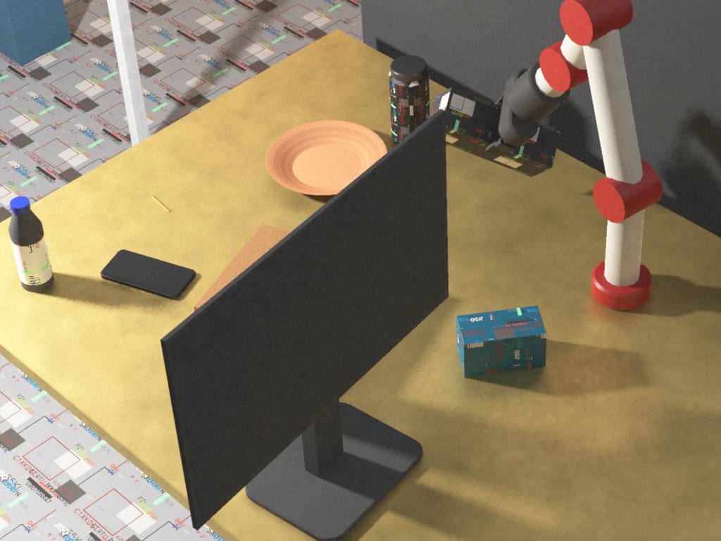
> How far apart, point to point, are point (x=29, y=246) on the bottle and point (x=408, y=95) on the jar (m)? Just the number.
0.68
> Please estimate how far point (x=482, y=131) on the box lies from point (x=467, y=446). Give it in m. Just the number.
0.55
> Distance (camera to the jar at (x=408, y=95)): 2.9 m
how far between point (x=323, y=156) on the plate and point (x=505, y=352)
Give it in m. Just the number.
0.6
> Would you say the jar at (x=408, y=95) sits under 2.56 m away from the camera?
No.
